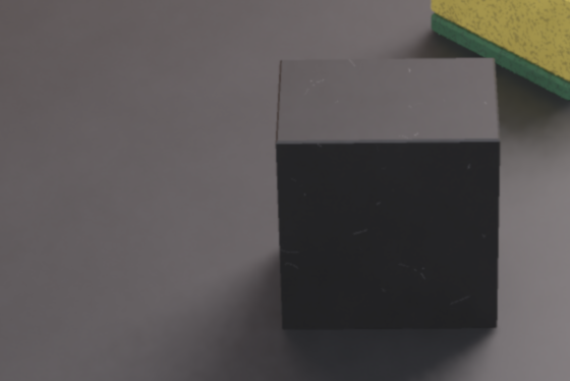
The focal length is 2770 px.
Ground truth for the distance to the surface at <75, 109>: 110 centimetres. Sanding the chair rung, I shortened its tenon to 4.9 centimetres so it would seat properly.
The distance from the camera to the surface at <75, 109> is 110 centimetres.
